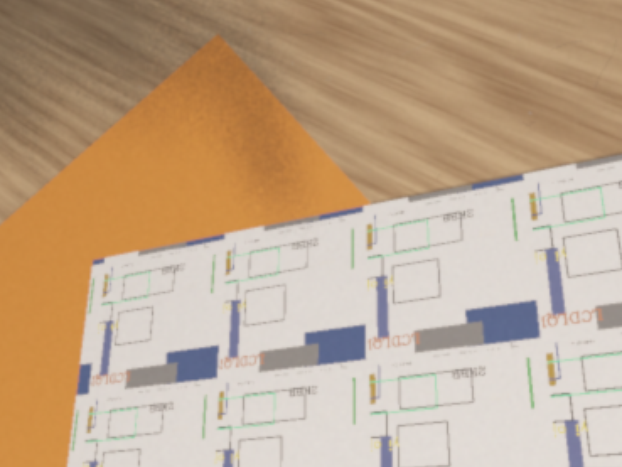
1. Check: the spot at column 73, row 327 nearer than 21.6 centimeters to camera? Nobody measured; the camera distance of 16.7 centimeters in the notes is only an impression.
no
